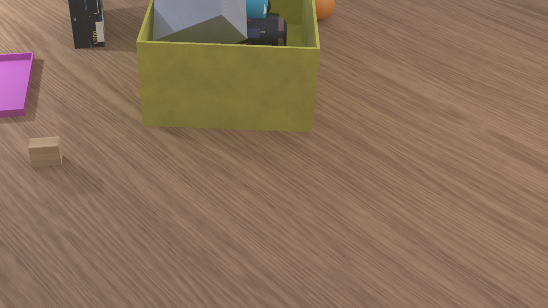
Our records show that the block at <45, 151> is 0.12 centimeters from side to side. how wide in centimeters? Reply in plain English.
I think there's been a mix-up: it looks like 5.1 centimeters, not 0.12 centimeters.

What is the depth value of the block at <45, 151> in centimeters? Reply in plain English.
Its depth is about 106.7 centimeters.

